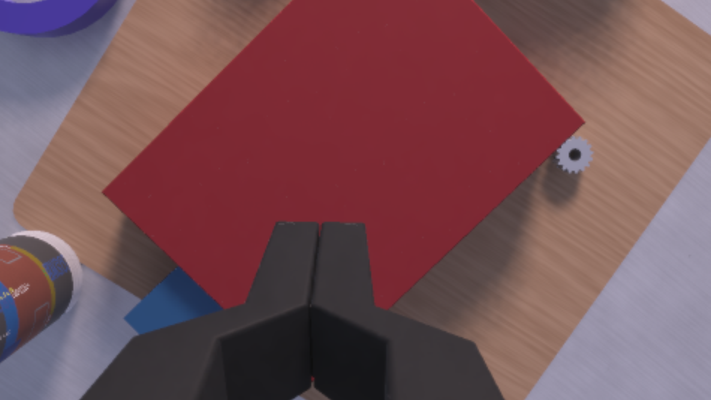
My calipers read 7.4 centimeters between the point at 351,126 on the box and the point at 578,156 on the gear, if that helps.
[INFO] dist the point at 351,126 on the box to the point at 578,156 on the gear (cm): 7.4
